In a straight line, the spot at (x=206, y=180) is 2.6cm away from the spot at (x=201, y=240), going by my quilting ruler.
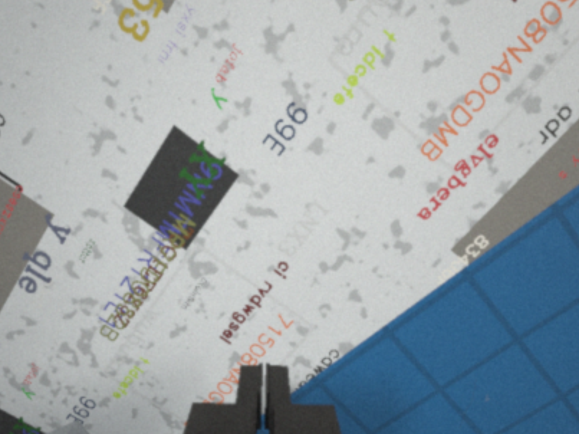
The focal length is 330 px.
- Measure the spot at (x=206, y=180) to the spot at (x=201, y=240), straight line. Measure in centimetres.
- 2.6cm
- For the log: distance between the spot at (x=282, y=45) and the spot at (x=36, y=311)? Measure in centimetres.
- About 15.9cm
